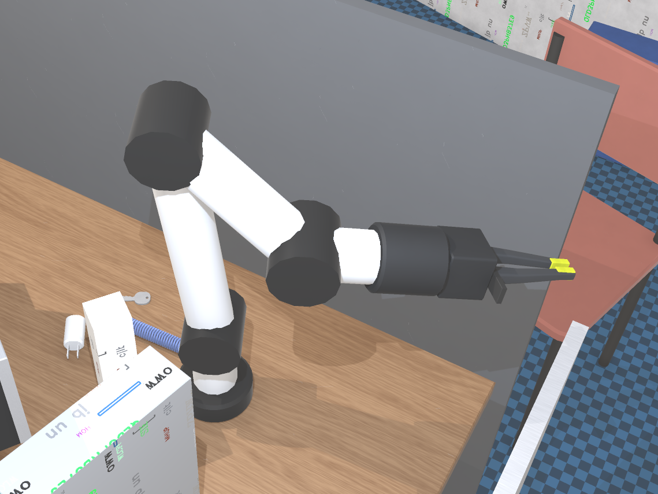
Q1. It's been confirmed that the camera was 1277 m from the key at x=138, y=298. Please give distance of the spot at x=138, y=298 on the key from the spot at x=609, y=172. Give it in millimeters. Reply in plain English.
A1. ~2099mm

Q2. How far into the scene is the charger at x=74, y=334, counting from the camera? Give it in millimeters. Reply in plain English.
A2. It's roughly 1199mm from the lens.

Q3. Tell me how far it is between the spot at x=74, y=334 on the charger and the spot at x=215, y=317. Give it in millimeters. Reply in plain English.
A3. 265mm or so.

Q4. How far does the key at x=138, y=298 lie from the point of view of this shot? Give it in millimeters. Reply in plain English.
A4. Roughly 1277mm. The 1277 m figure must have the wrong number or unit.

